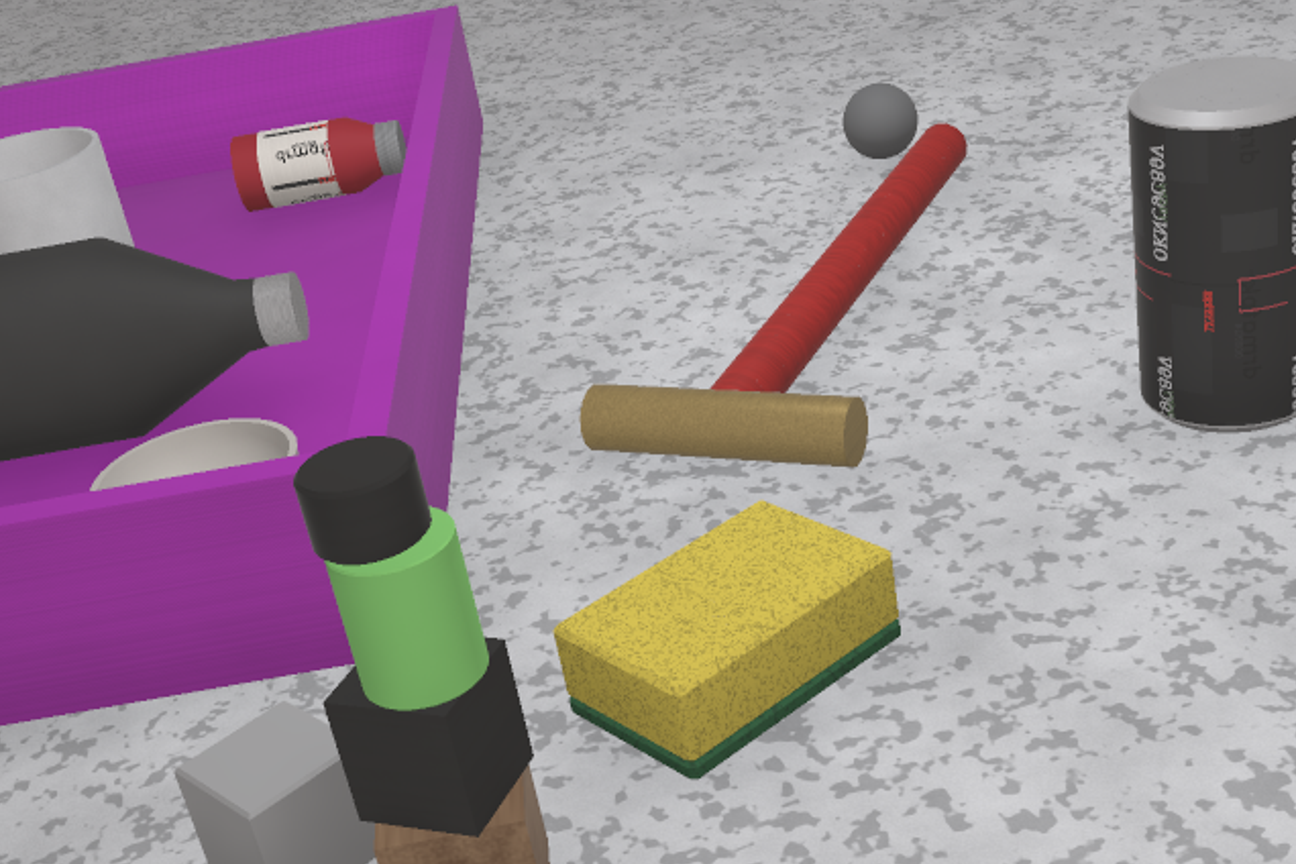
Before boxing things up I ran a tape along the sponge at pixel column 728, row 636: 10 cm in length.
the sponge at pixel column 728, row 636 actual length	10 cm
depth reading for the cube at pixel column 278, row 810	48 cm
